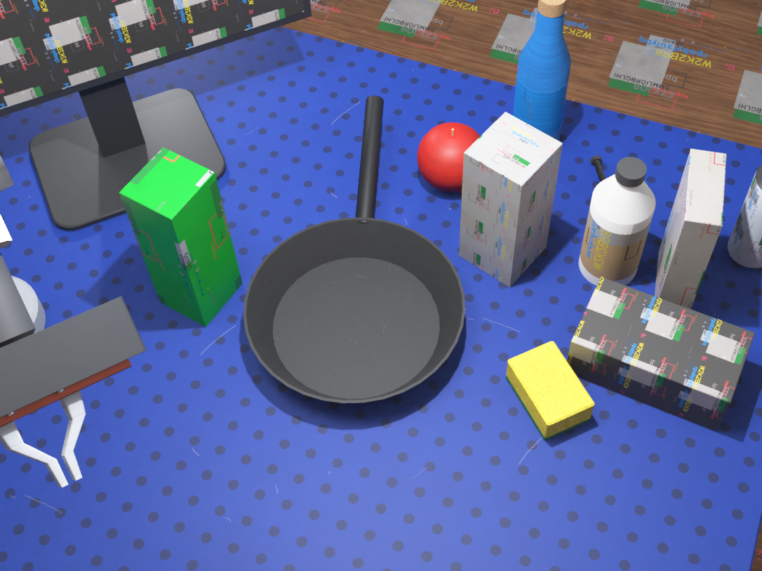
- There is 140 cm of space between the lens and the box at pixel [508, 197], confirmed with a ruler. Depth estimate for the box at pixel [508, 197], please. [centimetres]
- 140 cm
